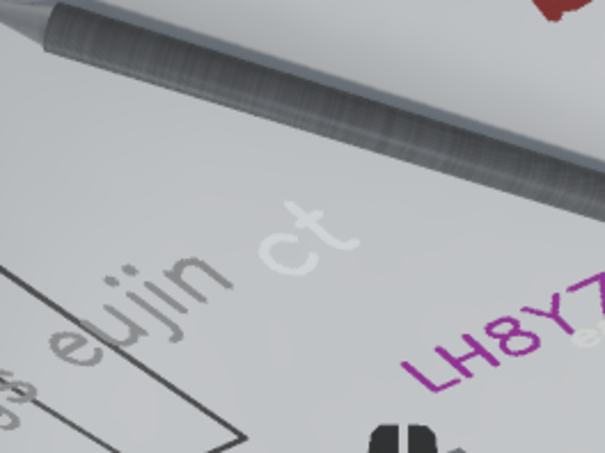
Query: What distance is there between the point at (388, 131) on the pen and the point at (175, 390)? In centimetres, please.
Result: 10 centimetres.
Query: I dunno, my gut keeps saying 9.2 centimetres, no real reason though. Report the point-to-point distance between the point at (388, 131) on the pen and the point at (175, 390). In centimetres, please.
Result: 10 centimetres.
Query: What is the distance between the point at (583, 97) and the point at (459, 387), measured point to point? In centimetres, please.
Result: 8.4 centimetres.
